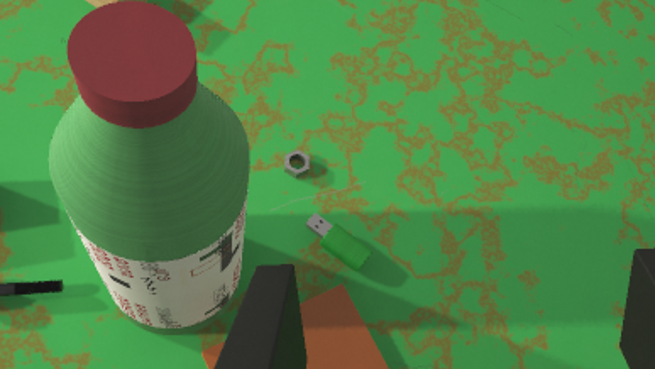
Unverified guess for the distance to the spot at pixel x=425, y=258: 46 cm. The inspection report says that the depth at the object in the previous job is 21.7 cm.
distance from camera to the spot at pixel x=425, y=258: 36.4 cm
